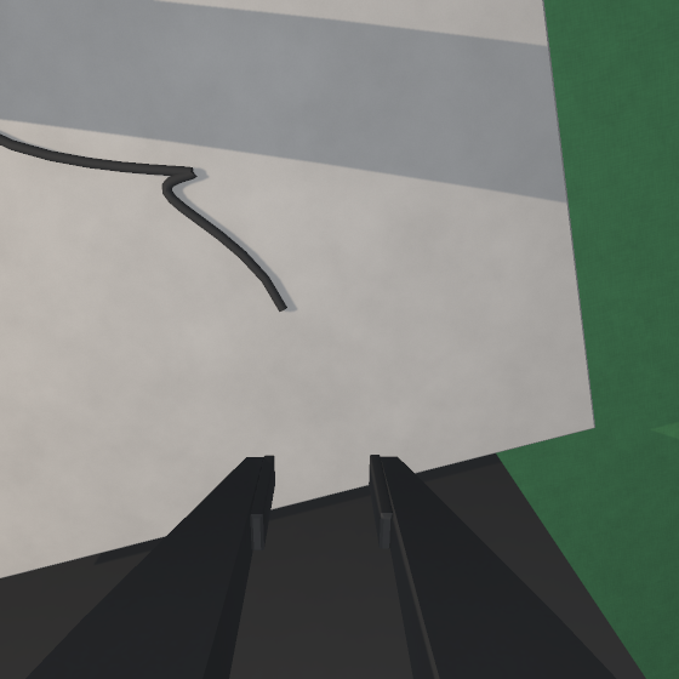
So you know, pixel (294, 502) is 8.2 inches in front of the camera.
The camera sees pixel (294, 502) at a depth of 8.2 inches.
